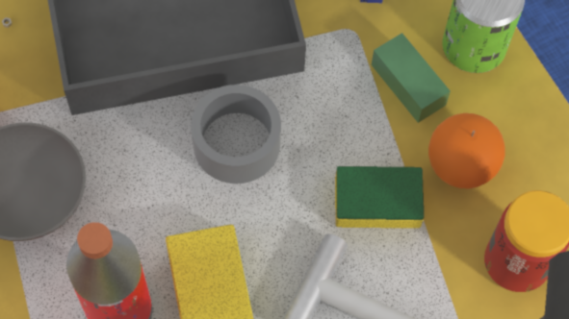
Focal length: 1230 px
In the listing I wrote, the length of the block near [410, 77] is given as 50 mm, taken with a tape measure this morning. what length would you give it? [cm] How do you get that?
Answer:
Real span = 5.0 cm (given)
No estimate is needed, so the answer is 5.0 cm.
